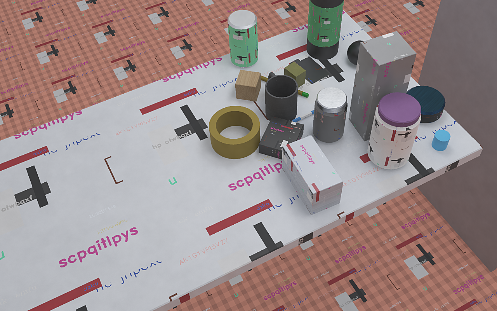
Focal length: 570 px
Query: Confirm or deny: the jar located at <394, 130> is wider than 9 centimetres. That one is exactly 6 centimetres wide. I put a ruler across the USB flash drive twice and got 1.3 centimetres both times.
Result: No.
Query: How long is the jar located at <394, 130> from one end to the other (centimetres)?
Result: 12 centimetres.
